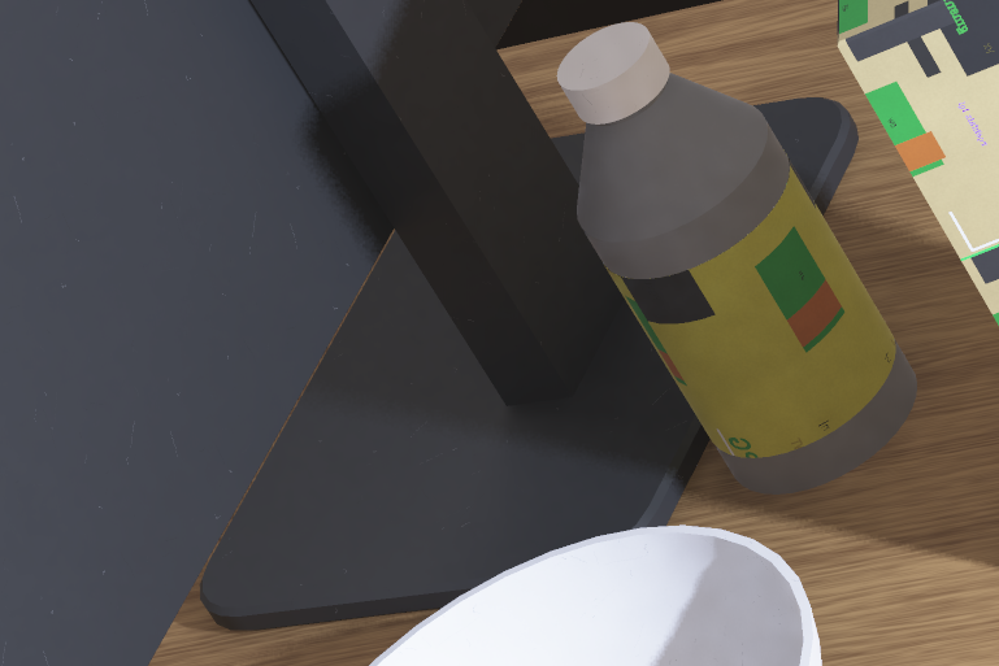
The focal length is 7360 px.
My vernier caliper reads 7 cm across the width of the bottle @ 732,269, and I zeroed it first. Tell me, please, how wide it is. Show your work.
True size = 7.0 cm (as stated)
No estimate is needed, so the answer is 7.0 cm.
